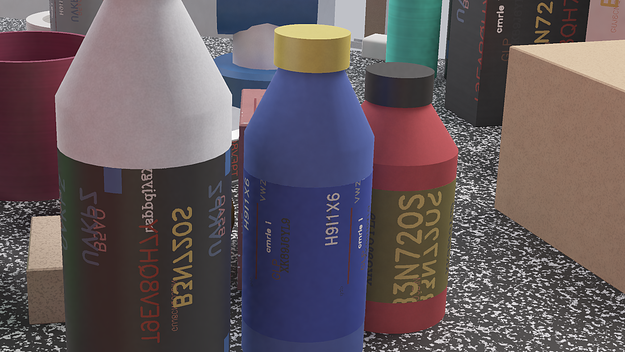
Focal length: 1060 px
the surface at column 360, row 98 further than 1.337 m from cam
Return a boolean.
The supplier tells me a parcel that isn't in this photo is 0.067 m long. False.
